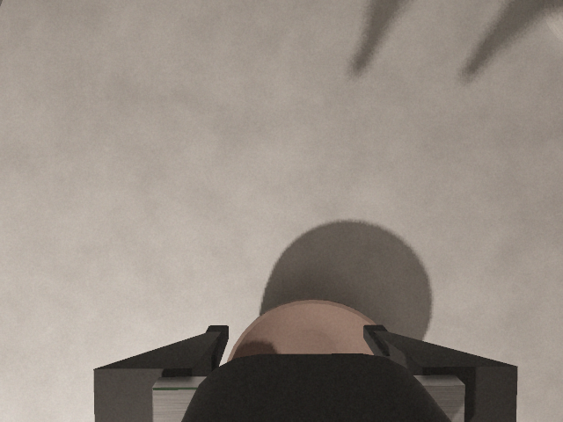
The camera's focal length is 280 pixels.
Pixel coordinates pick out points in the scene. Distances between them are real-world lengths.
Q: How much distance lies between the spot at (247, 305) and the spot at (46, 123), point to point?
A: Approximately 10.2 inches.
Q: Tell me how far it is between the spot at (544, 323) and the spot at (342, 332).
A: roughly 7.6 inches
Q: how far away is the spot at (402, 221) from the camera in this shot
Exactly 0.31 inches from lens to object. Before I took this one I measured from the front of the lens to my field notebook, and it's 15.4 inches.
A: About 10.5 inches, going by the photo. Is 0.31 inches a typo?
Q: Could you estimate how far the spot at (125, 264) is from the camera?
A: Its depth is about 10.7 inches.
